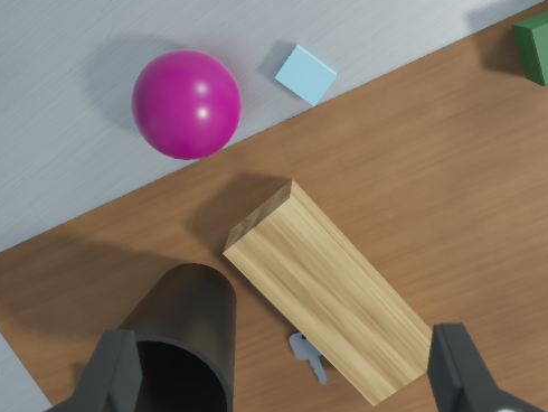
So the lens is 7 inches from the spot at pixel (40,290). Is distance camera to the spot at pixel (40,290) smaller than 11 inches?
Yes
